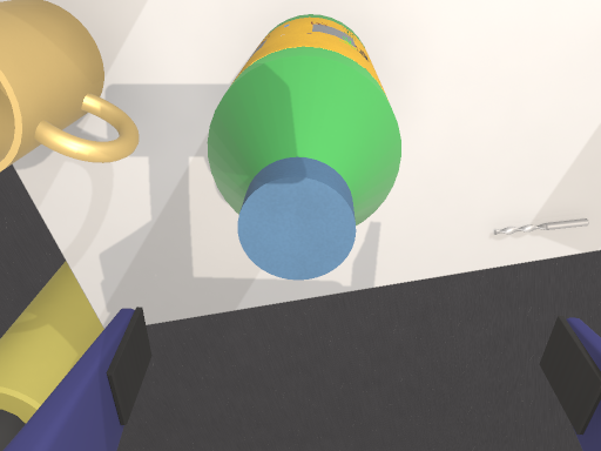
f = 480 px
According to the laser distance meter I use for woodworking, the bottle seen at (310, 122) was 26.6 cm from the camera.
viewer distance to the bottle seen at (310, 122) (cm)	26.6
